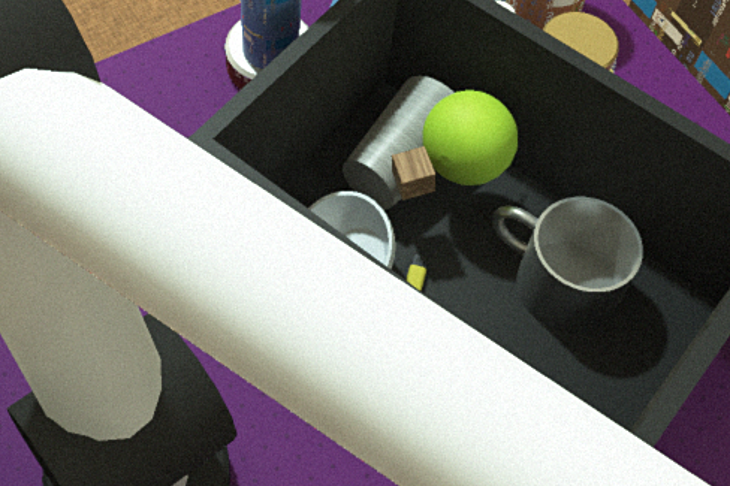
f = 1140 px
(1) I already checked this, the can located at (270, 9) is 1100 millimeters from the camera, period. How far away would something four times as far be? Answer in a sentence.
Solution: That comes to 4400 millimeters.
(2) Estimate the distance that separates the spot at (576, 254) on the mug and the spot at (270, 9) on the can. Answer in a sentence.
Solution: It comes to 388 millimeters.
